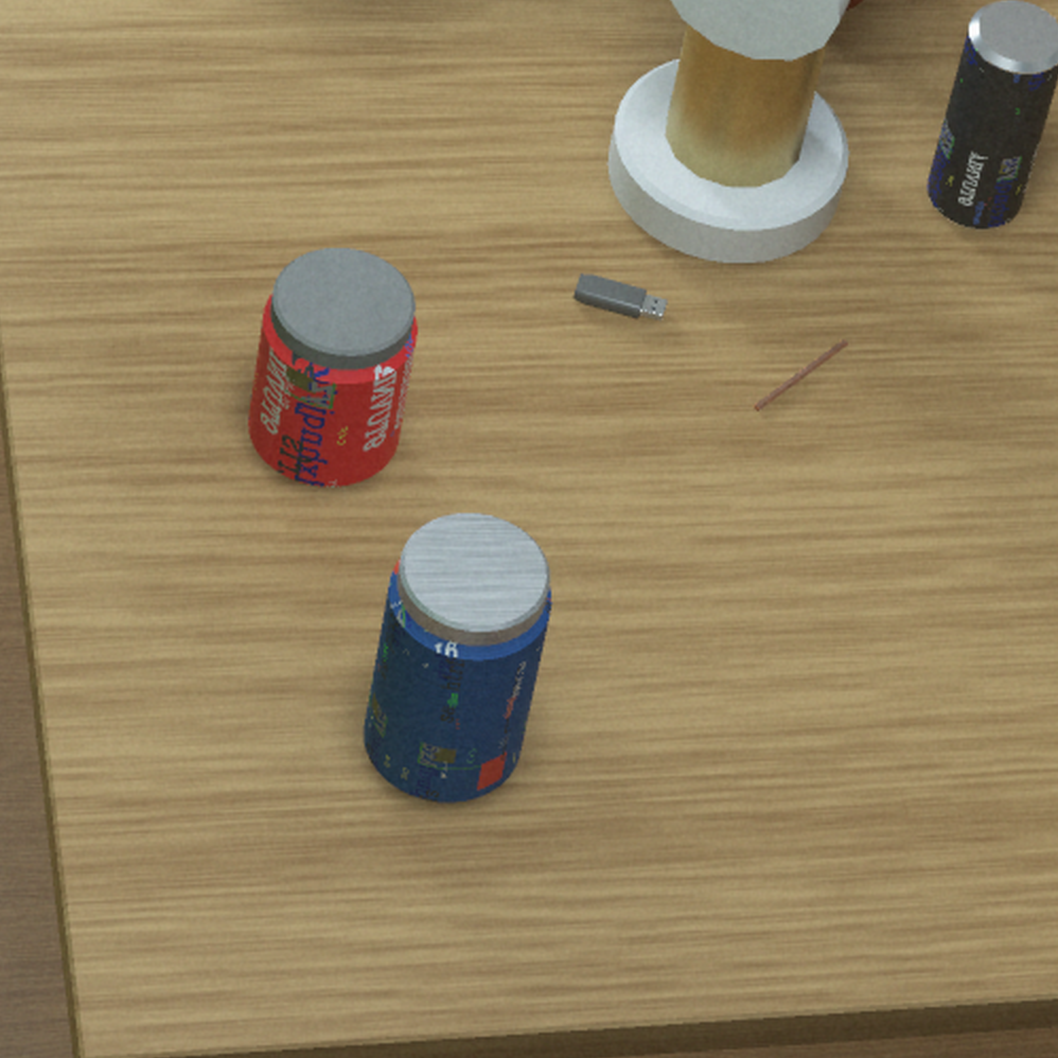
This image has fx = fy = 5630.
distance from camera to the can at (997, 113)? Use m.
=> approx. 3 metres
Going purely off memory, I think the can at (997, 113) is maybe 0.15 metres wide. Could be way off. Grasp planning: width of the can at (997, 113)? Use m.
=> approx. 0.05 metres
